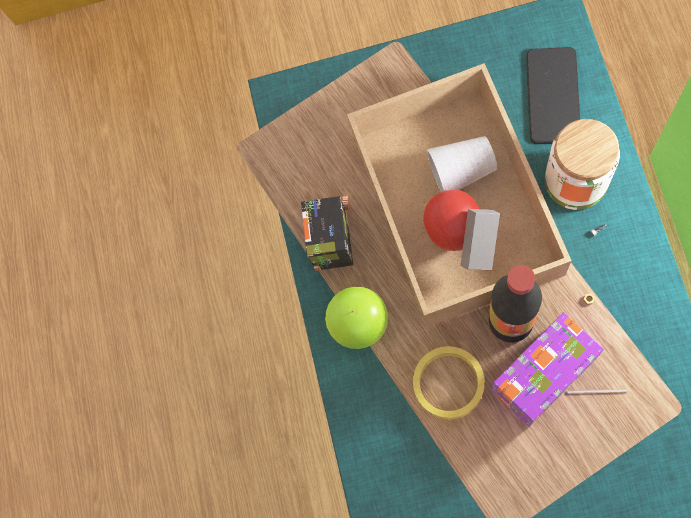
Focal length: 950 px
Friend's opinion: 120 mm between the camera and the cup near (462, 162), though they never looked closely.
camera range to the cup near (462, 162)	1267 mm
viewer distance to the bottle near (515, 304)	1101 mm
